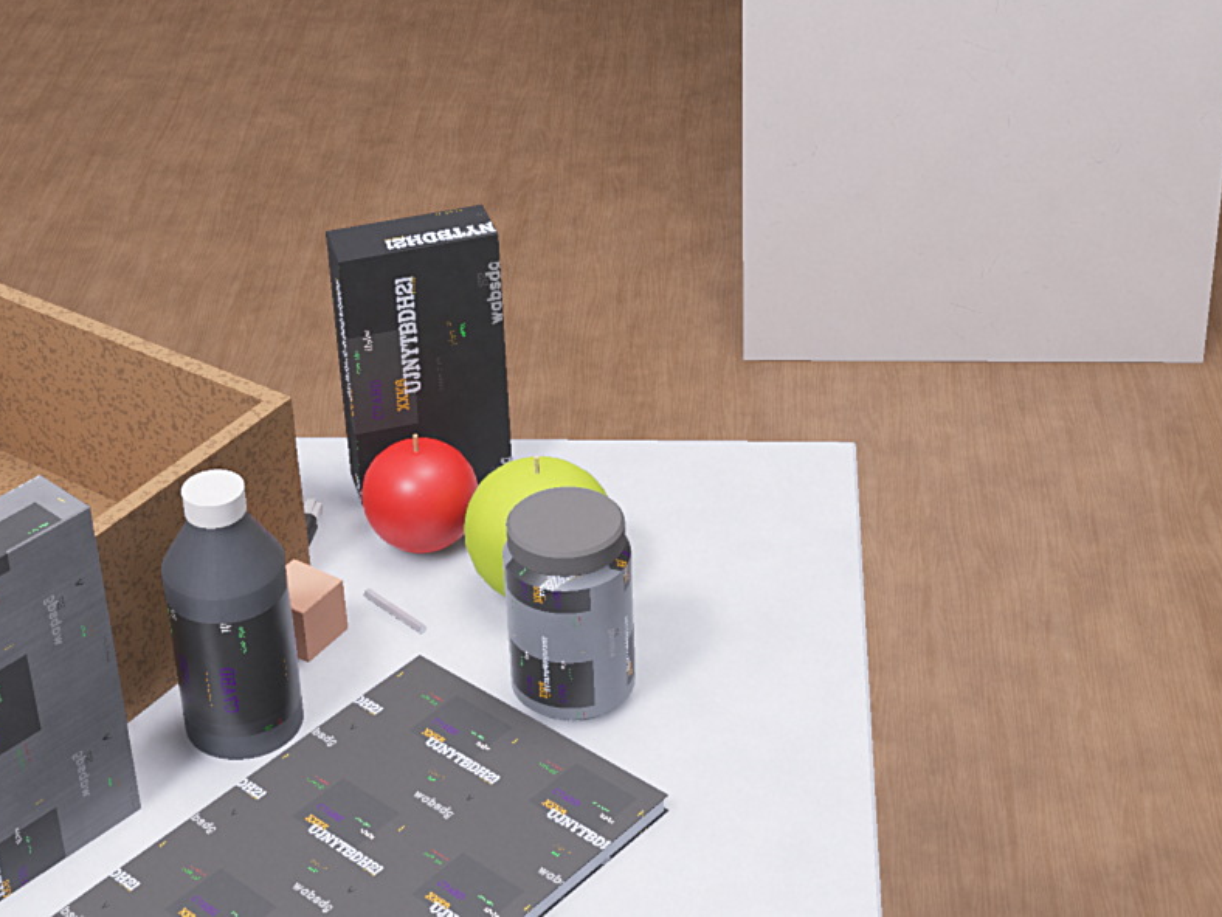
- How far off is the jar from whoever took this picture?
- about 121 centimeters
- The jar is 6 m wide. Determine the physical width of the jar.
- It looks closer to 6 centimeters, so I'd double-check that 6 m.
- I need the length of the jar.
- about 12 centimeters
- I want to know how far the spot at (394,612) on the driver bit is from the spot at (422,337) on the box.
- about 16 centimeters
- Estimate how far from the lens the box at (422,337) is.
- about 138 centimeters
